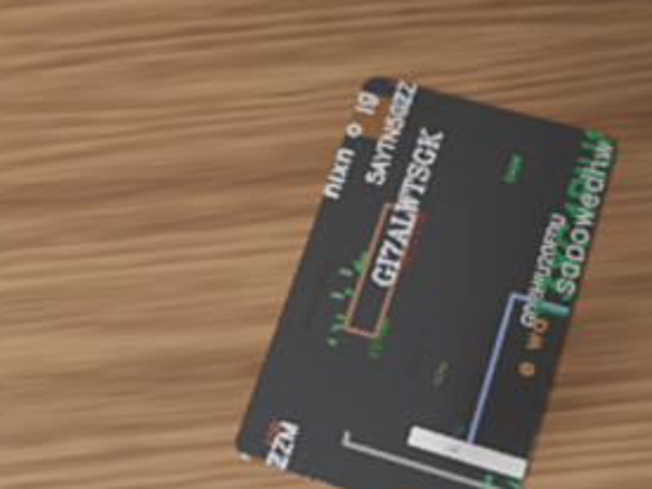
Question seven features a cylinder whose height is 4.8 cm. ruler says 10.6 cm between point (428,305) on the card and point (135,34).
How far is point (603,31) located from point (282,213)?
Straight line: 9.4 cm.
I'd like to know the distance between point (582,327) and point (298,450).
Straight line: 7.1 cm.
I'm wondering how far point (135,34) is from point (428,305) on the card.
10.6 cm, going by the figure you gave.
